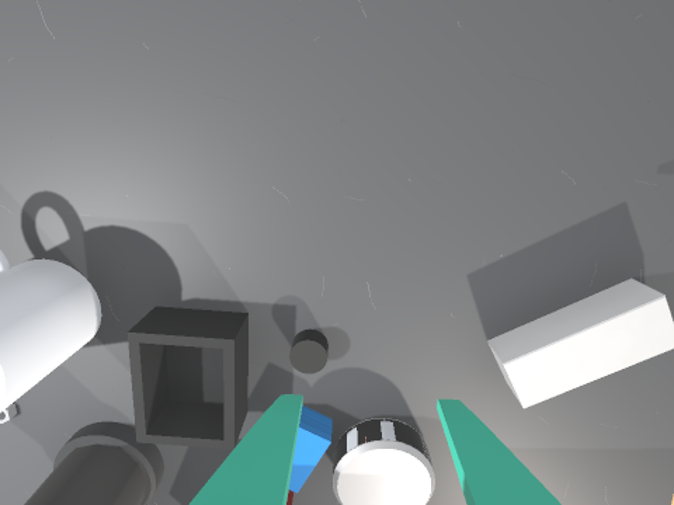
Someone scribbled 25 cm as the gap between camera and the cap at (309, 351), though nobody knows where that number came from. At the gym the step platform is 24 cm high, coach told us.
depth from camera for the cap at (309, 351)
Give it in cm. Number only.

31.6

